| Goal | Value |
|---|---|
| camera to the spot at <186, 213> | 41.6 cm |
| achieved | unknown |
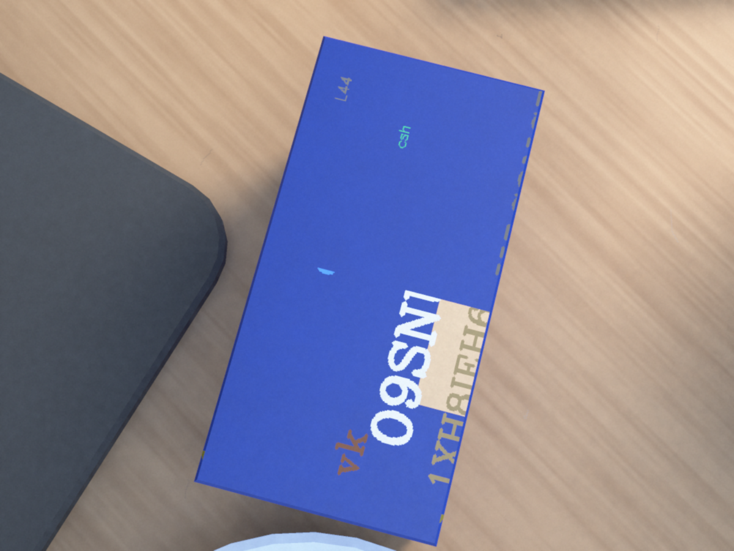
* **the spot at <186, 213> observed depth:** 36.2 cm
